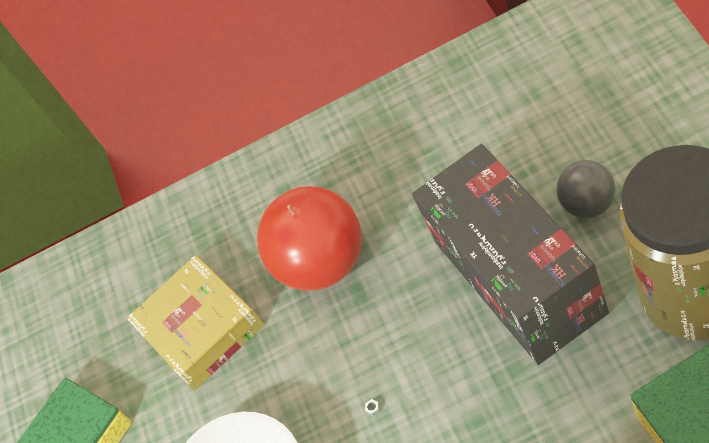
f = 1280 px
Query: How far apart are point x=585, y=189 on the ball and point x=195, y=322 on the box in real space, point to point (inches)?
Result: approximately 12.1 inches
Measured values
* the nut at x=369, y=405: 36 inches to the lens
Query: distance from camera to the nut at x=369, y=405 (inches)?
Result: 36 inches
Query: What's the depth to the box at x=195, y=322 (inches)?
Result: approximately 38 inches
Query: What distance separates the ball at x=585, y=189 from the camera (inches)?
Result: approximately 35.8 inches
